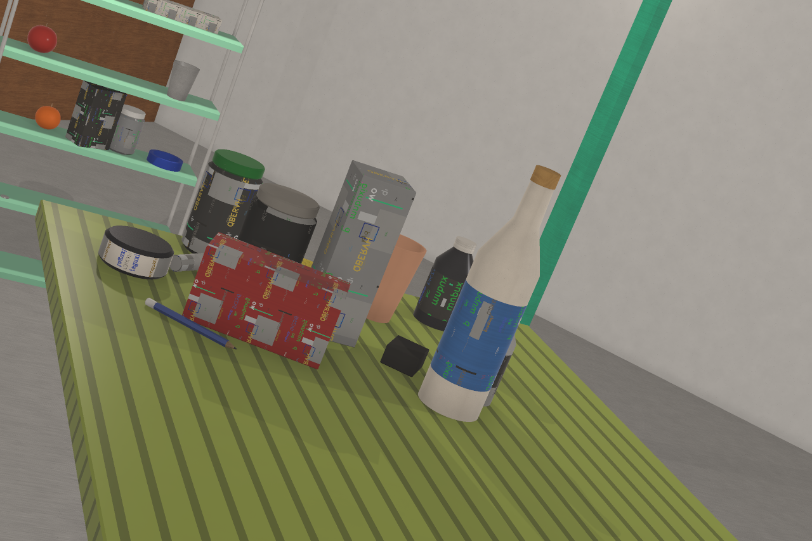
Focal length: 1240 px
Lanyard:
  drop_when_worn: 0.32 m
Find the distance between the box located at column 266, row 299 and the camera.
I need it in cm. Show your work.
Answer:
Actual size: about 10.7 cm
Endpoints: (249, 342), (282, 256)
Size in pixels = sqrt((282 - 249)^2 + (342 - 256)^2) = 92 px
Depth = focal length * actual size / size in pixels = 1240 * 10.7 / 92 = 144.2 cm
